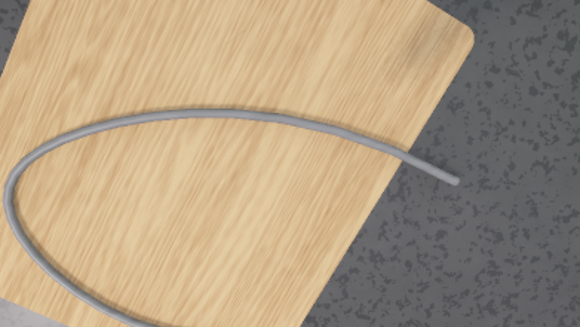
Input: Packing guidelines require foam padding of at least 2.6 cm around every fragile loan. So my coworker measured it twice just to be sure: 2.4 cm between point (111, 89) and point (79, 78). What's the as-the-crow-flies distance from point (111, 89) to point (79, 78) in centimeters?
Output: The Euclidean distance from point (111, 89) to point (79, 78) measures 2.4 cm.
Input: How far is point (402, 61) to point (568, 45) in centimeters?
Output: Taking depth into account, point (402, 61) and point (568, 45) are 12.5 cm apart.
